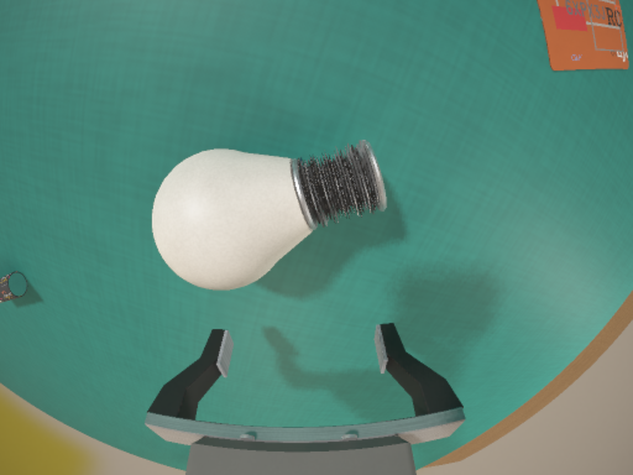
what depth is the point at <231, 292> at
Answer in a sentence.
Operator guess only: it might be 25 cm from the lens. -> That's 15.2 cm.
